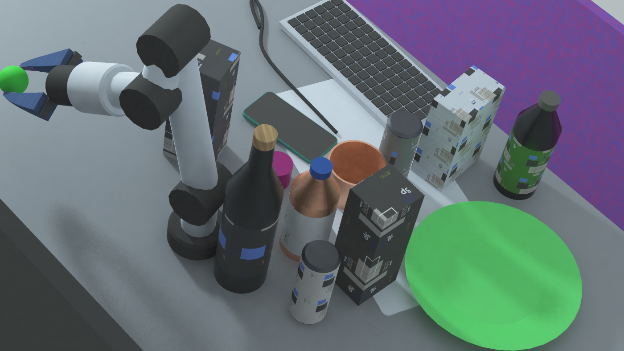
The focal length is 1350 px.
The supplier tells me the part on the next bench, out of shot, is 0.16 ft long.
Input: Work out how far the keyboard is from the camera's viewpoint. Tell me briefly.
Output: The camera is 7.2 ft from the keyboard.
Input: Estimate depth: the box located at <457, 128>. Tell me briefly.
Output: Roughly 6.4 ft.
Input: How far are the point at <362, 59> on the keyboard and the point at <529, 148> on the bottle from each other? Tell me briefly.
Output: Somewhere around 1.1 ft.
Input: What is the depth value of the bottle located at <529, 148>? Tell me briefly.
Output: The depth is 6.5 ft.
